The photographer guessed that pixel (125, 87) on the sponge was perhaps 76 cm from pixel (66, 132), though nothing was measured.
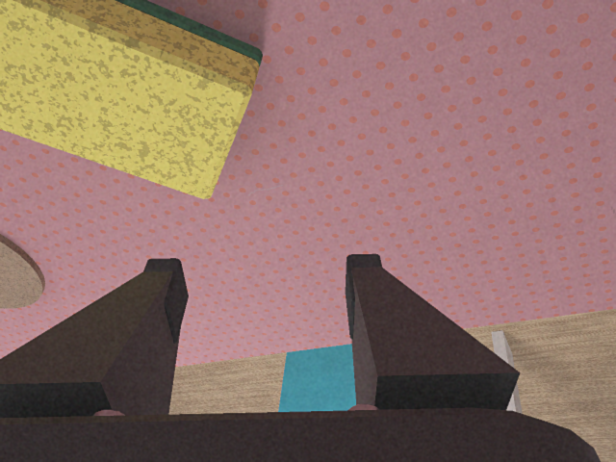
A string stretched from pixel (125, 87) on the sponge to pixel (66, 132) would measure 3.4 cm.
